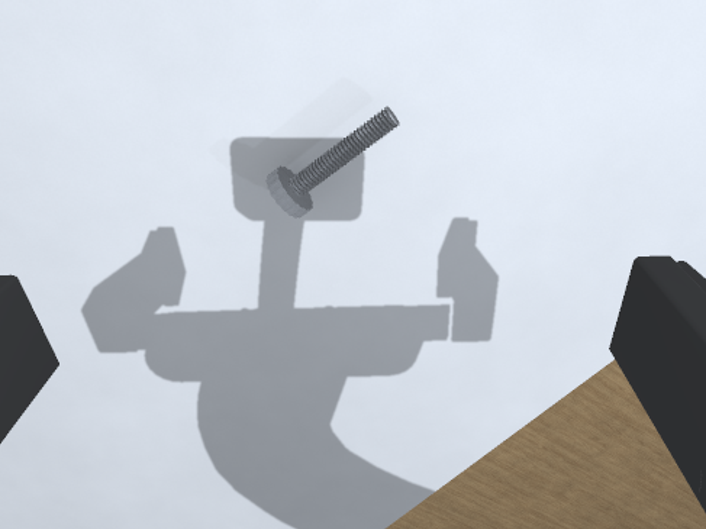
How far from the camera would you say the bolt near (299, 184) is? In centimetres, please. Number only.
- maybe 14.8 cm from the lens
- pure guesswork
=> 17.8
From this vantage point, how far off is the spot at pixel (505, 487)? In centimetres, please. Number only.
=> 147.7
